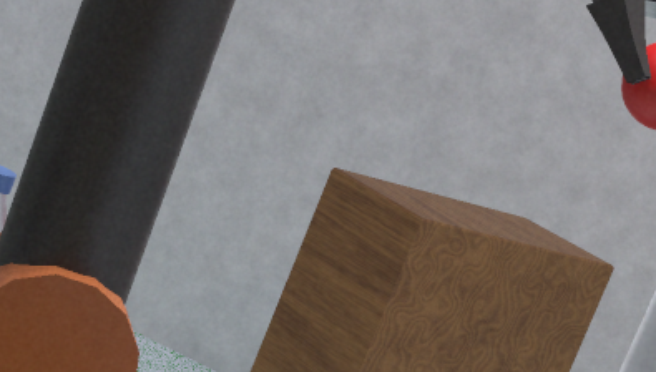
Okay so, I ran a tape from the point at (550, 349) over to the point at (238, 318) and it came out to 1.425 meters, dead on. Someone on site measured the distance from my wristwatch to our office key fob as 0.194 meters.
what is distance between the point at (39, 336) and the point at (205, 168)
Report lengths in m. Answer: 3.925 meters
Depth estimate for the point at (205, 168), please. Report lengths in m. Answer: 5.202 meters
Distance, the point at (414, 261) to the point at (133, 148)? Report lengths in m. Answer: 2.335 meters
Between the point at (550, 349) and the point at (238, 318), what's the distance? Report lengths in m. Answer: 1.425 meters
